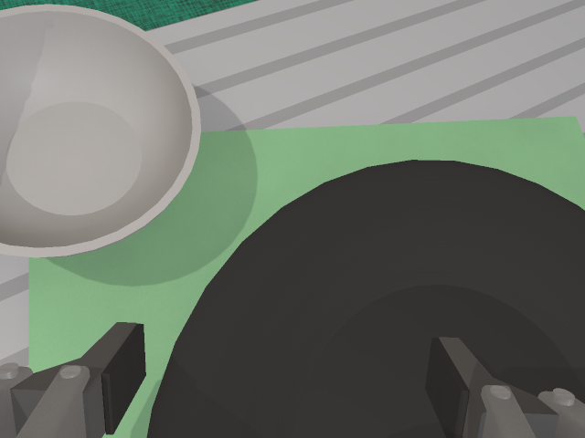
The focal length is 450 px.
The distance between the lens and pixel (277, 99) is 8.1 inches.
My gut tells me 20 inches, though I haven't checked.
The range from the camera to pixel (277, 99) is 8.1 inches.
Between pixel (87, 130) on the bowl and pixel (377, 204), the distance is 4.7 inches.
